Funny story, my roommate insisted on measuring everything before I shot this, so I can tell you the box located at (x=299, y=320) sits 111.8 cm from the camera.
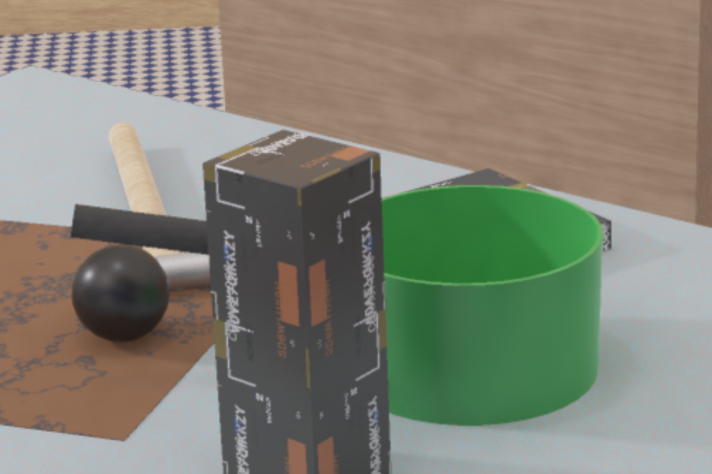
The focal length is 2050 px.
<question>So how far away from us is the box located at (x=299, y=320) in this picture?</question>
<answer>111.8 cm</answer>
